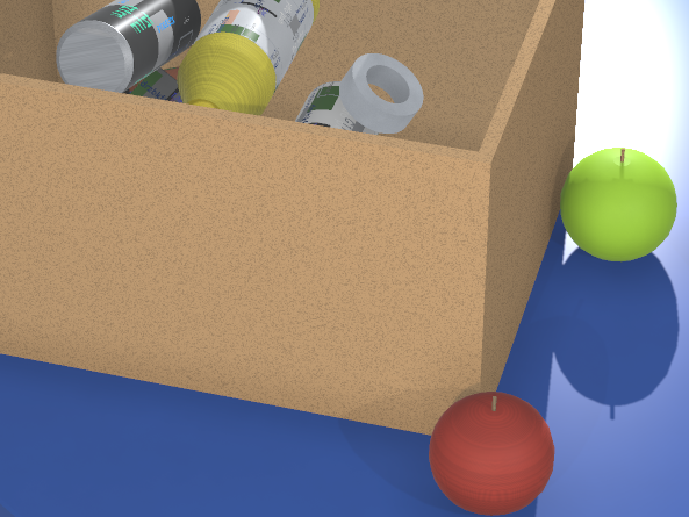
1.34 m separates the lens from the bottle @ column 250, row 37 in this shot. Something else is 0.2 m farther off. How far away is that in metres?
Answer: 1.54 m
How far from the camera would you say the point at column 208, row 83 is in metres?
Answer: Approximately 1.32 m
